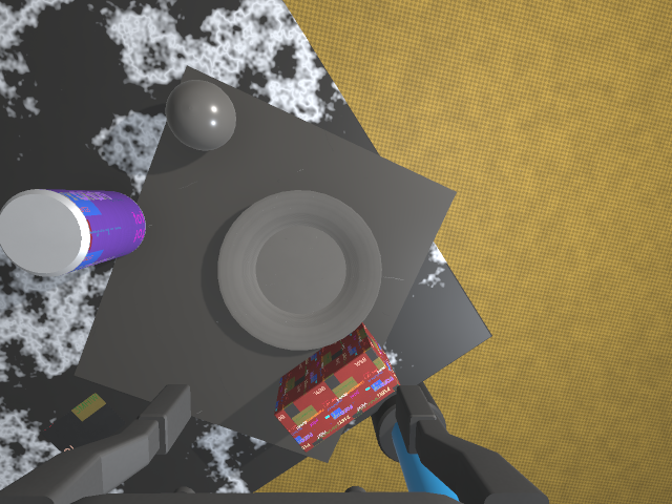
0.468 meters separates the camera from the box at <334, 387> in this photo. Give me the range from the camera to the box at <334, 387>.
0.468 meters
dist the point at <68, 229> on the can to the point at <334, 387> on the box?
0.36 meters
